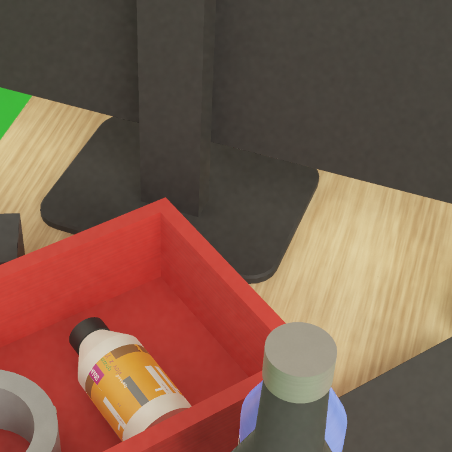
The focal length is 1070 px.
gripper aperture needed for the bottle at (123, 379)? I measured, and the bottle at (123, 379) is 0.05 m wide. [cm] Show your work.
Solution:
True size ≈ 5.0 cm (given)
So the width is 5.0 cm.
